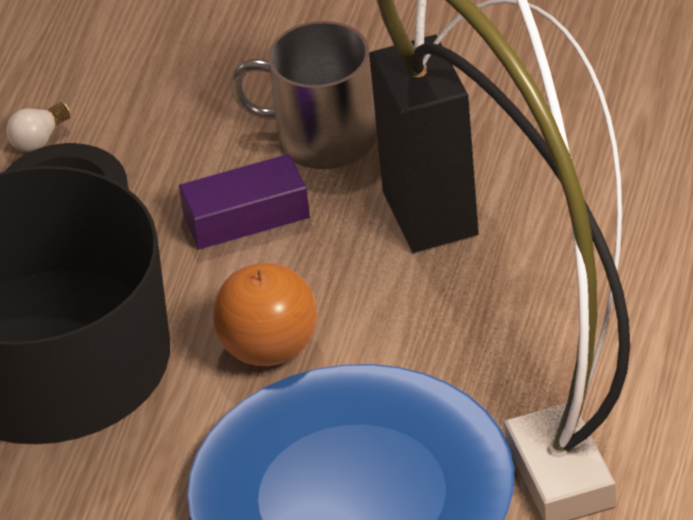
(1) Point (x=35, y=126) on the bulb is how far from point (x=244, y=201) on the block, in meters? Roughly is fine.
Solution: 0.2 meters.
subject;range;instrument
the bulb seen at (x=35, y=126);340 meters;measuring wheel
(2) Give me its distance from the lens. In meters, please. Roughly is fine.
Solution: About 3 meters, going by the photo. Is 340 meters a typo?
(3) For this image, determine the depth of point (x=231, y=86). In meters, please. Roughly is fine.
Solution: 3 meters.
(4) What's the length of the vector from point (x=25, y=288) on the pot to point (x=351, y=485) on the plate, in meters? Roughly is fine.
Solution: 0.4 meters.
